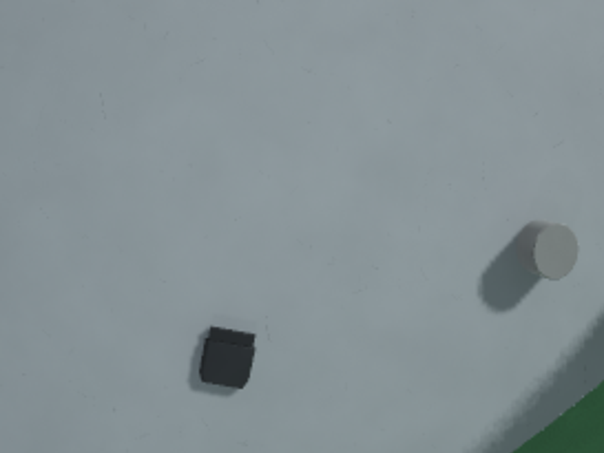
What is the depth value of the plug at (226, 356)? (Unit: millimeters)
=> 382 mm
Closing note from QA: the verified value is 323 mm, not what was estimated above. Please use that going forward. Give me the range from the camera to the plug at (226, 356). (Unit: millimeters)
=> 323 mm
